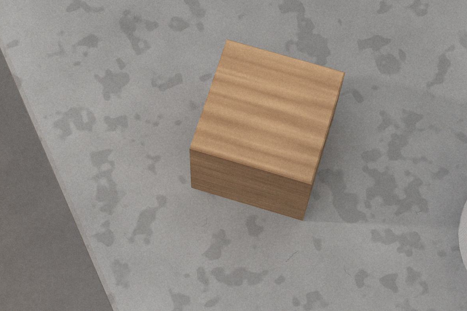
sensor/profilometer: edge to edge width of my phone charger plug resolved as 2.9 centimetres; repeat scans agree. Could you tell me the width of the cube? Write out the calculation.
Depth ≈ 44.8 cm
Edge pixels: (202, 110), (324, 146)
Size in the image = √((324 − 202)² + (146 − 110)²) = 127 px
Focal length ≈ 1220 px
Real size = depth × size in the image / focal length = 44.8 × 127 / 1220 = 4.7 cm
